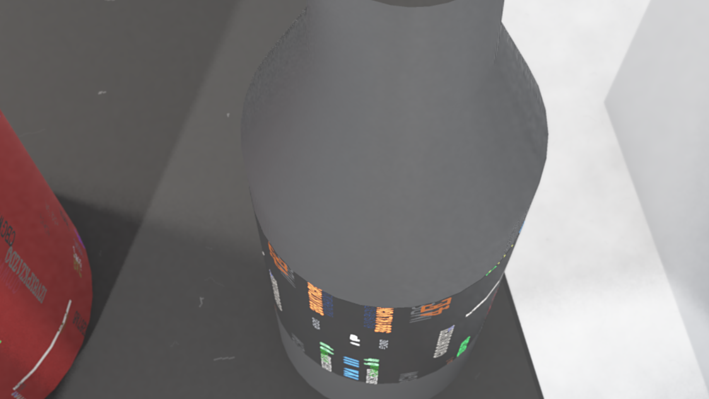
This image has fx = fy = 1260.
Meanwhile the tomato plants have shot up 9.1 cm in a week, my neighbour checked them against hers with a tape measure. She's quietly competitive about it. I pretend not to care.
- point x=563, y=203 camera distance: 125 cm
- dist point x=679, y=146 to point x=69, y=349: 84 cm
